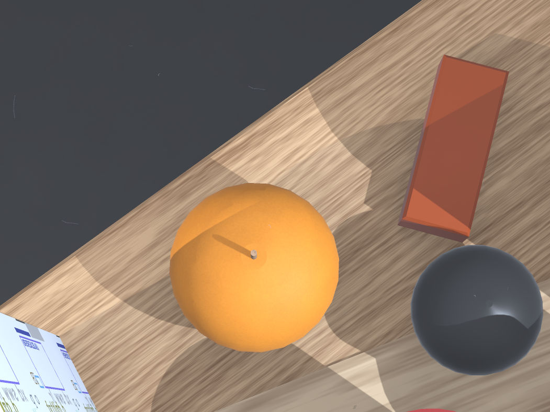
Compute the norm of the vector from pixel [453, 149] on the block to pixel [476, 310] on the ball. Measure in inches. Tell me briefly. About 3.4 in, straight-line.
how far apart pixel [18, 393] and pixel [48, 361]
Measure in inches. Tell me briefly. approx 3.7 in
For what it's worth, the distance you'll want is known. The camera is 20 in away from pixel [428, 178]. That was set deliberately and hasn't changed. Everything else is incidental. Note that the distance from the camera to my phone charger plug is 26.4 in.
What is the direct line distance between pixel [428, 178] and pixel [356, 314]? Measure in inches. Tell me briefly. I get 2.8 in.
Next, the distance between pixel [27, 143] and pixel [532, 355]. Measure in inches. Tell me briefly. 35.3 in
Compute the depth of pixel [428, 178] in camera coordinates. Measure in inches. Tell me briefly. 20 in.
